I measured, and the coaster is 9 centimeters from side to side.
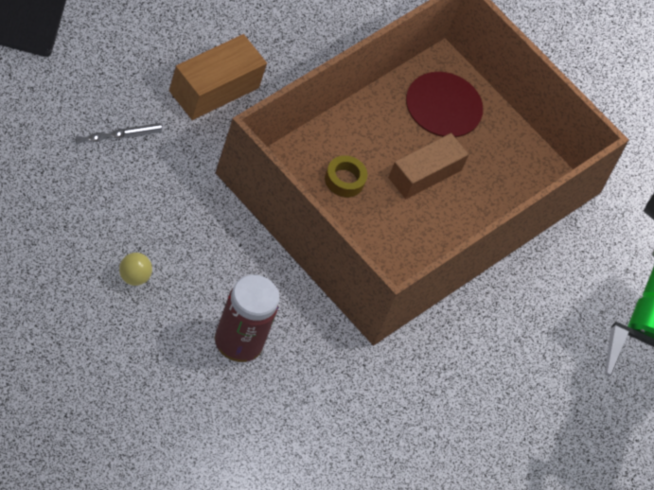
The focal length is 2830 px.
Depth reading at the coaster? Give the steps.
Real size ≈ 9.0 cm, as given
Edge pixels: (409, 87), (479, 122)
Size in the image = √((479 - 409)² + (122 - 87)²) = 78 px
Depth = focal length × real size / size in the image = 2830 × 9.0 / 78 = 326.5 cm
